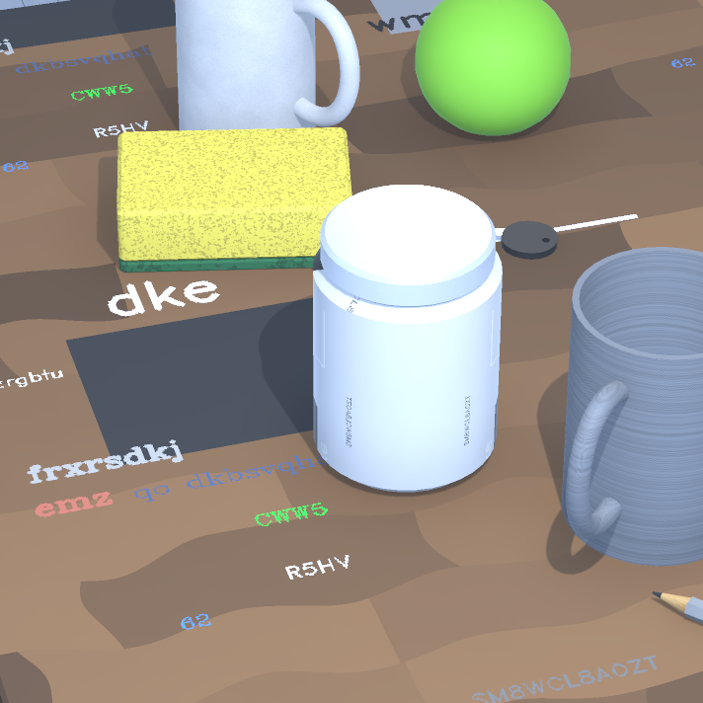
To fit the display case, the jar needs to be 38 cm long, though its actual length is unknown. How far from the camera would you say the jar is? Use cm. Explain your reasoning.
Physical span ≈ 13.5 cm
Endpoints: (407, 185), (407, 491)
Span in the image = 491 − 185 = 306 px
Focal length ≈ 3280 px
Depth = focal length × physical span ÷ span in the image = 3280 × 13.5 ÷ 306 = 144.7 cm
